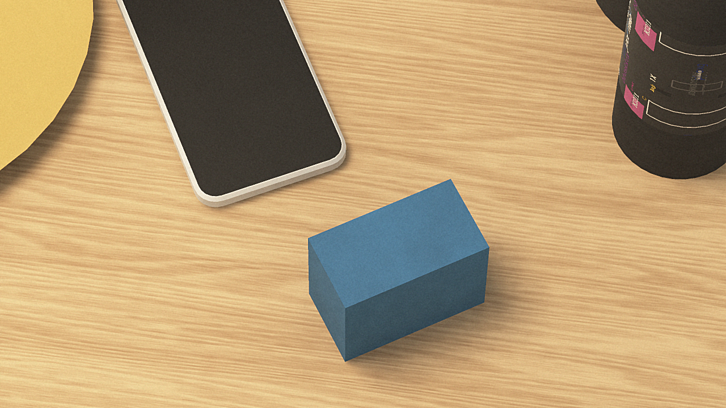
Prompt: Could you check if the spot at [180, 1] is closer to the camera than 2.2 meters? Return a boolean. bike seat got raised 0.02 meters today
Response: true

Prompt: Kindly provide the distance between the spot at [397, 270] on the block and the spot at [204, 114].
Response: 0.14 meters

